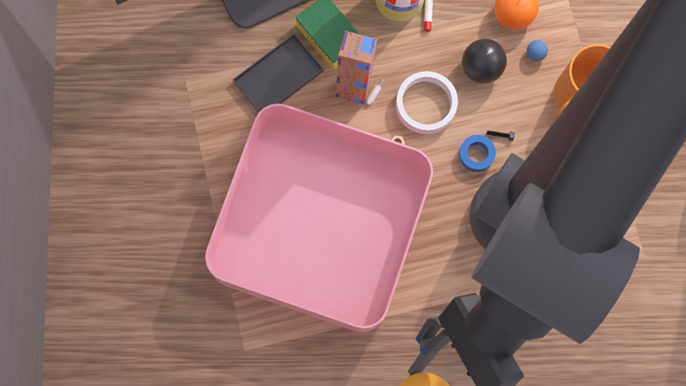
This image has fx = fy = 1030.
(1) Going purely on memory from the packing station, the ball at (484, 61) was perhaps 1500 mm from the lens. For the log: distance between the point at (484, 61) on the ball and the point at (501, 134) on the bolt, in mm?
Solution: A straight line from the point at (484, 61) on the ball to the point at (501, 134) on the bolt would be 117 mm long.
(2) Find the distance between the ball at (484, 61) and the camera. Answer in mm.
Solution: The depth of the ball at (484, 61) is 1546 mm.
